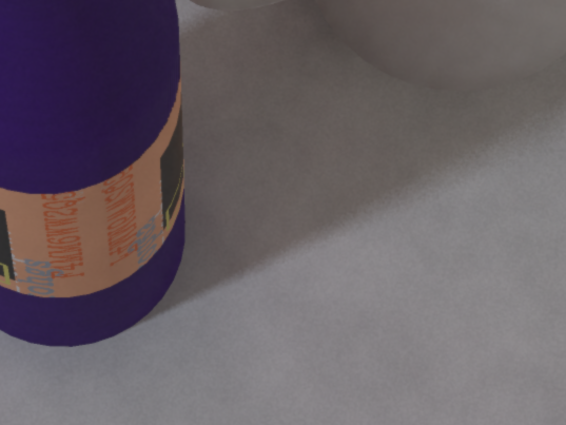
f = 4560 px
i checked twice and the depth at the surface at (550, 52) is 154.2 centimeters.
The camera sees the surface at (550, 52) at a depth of 154.2 centimeters.
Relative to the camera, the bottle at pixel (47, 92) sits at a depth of 131.8 centimeters.
